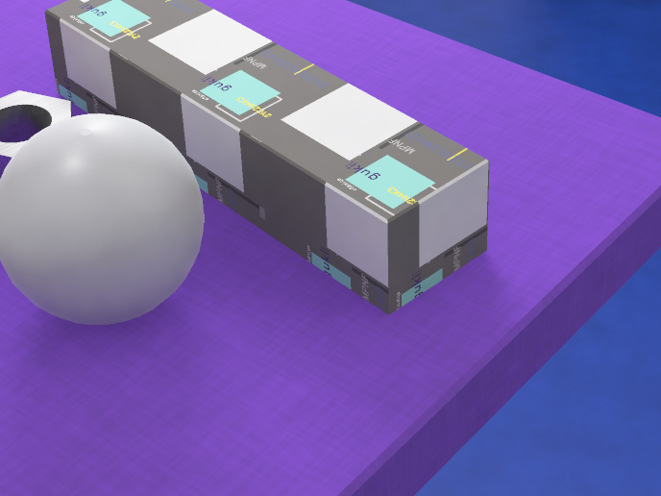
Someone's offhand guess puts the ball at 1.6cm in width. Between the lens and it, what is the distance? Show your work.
Real size ≈ 6.4 cm
Endpoints: (23, 293), (172, 144)
Size in the image = √((172 − 23)² + (293 − 144)²) = 211 px
Focal length ≈ 1550 px
Depth = focal length × real size / size in the image = 1550 × 6.4 / 211 = 47.0 cm
